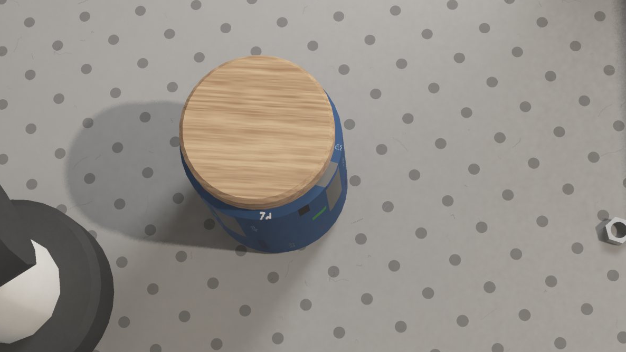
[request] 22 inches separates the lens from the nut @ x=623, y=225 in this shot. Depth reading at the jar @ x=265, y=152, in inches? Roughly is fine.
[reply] The camera is 18 inches from the jar @ x=265, y=152.
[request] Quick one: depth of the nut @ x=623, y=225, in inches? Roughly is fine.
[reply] It's 22 inches away.
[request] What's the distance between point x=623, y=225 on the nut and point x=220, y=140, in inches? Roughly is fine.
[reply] It comes to 9 inches.
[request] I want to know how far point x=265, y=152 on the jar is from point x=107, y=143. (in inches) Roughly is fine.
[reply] I get 6 inches.
